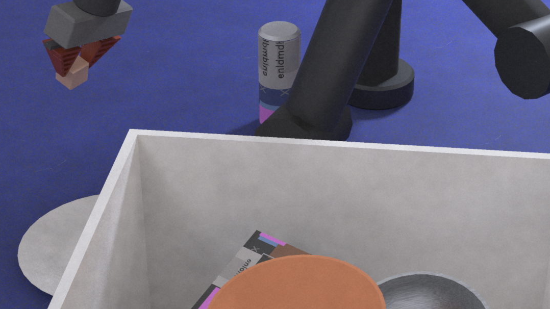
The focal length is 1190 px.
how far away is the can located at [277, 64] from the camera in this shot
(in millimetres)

Approximately 1469 mm

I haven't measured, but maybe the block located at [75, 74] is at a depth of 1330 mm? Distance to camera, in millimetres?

Approximately 1430 mm

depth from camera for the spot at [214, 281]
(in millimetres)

Approximately 1043 mm

